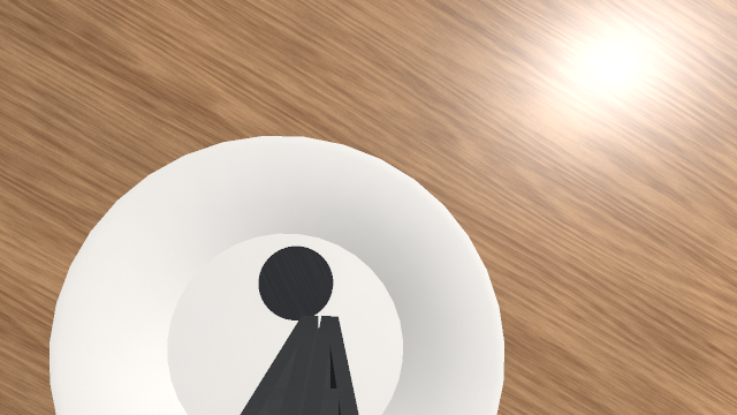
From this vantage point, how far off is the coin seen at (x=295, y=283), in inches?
6.5 in
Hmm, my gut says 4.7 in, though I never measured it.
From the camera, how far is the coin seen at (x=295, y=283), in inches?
6.5 in
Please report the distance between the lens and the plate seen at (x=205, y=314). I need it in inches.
6.5 in
